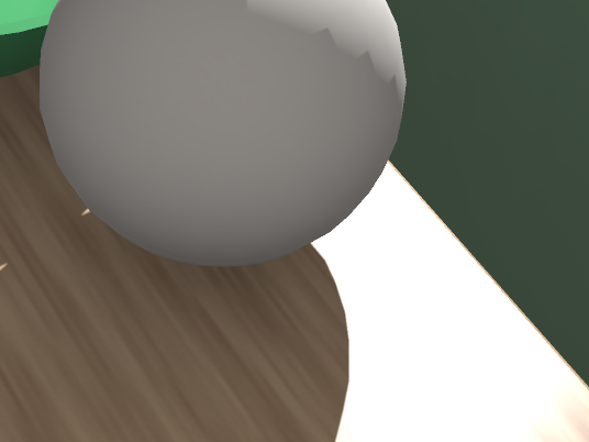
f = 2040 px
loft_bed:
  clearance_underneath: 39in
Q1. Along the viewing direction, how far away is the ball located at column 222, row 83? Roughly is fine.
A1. 11in

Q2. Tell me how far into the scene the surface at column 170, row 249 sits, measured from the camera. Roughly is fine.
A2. 12in

